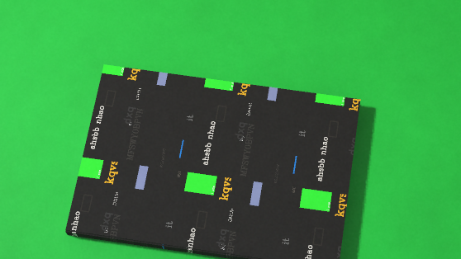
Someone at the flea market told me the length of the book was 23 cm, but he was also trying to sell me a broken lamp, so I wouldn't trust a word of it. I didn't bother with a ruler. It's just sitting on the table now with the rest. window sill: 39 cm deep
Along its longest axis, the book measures 19.6 cm.
